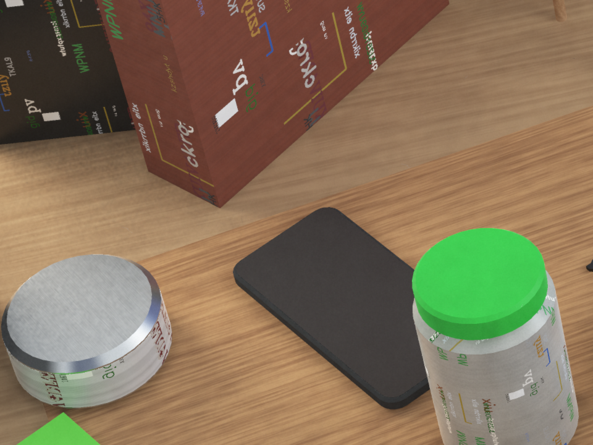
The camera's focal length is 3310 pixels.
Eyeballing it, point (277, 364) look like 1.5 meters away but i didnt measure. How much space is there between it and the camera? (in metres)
1.71
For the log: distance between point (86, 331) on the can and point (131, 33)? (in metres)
0.16
